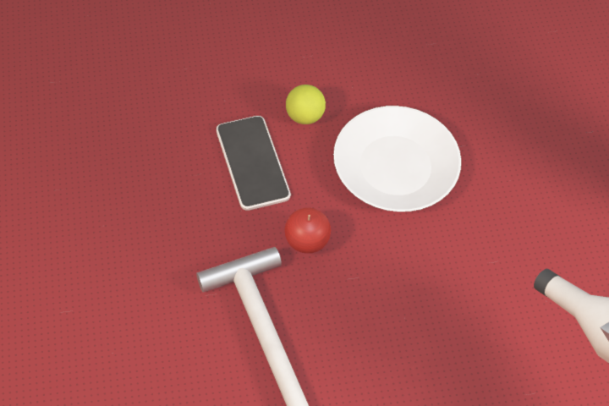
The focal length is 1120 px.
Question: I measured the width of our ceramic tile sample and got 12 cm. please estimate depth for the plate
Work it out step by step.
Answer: True size ≈ 17.6 cm
Edges: (334, 158), (460, 158)
Size in pixels = 460 − 334 = 126 px
Depth = focal length × true size / size in pixels = 1120 × 17.6 / 126 = 156.4 cm
